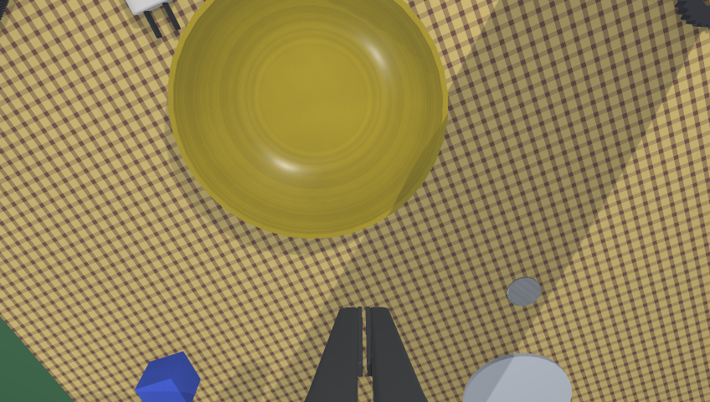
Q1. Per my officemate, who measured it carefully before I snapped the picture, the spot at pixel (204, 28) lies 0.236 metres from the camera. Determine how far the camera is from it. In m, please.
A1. 0.236 metres

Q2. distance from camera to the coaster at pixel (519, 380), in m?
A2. 0.356 metres

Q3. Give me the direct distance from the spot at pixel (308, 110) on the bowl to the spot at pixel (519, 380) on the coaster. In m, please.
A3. 0.239 metres

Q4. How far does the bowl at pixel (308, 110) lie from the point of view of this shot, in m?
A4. 0.279 metres

